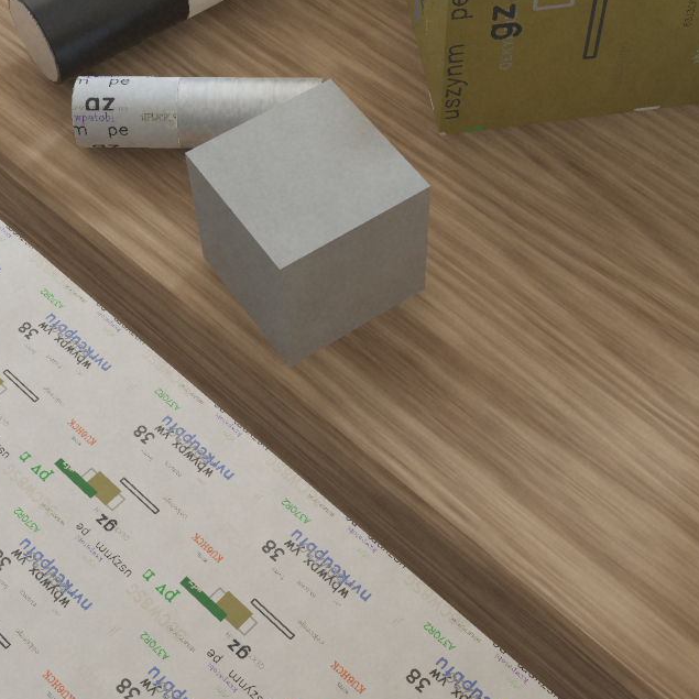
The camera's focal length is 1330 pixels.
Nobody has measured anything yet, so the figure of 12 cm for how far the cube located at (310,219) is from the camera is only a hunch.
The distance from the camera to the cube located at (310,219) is 22.4 cm.
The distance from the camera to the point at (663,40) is 25.9 cm.
